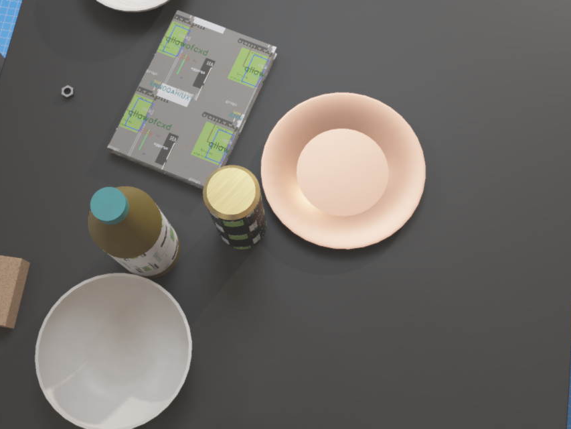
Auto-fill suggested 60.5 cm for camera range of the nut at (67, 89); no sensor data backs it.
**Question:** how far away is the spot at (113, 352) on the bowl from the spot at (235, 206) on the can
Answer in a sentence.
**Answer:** Going straight from the spot at (235, 206) on the can to the spot at (113, 352) on the bowl covers 22.5 cm.

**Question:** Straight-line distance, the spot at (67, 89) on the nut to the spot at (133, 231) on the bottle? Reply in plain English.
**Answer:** Straight-line distance, the spot at (67, 89) on the nut to the spot at (133, 231) on the bottle: 27.6 cm.

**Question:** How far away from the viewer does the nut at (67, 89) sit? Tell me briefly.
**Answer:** The depth of the nut at (67, 89) is 82.9 cm.

